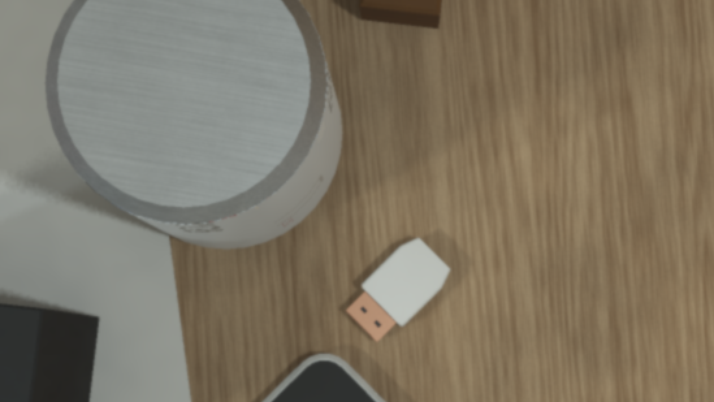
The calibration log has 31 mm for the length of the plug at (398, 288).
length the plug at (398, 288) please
According to the information above, 31 mm.

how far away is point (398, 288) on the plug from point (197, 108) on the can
I get 116 mm.

